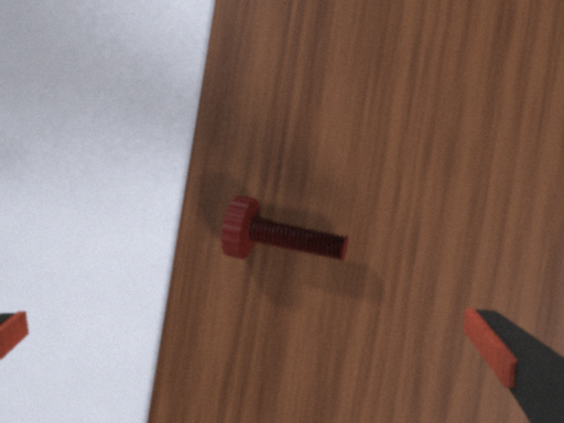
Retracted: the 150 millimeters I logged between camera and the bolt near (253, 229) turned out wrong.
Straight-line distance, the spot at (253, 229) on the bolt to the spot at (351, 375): 54 millimeters.
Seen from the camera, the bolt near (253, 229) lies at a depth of 155 millimeters.
